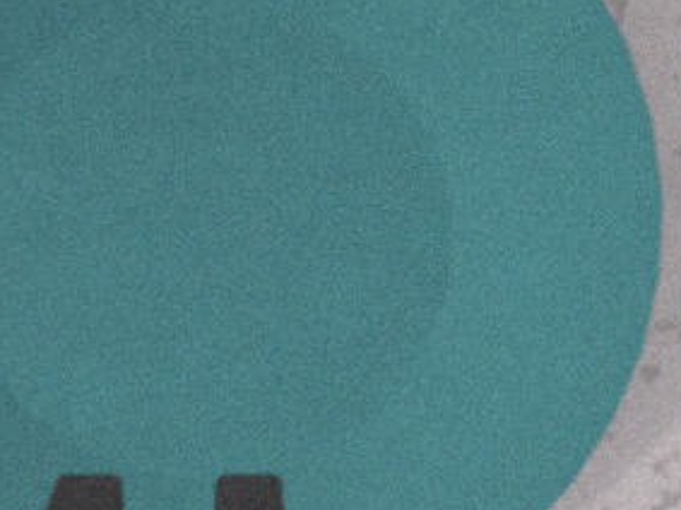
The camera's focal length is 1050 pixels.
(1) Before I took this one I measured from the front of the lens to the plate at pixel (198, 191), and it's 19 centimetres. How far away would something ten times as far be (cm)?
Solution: 190 centimetres
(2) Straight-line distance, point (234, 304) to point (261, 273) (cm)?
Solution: 0.8 centimetres
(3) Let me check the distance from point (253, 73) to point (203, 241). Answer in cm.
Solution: 3.2 centimetres
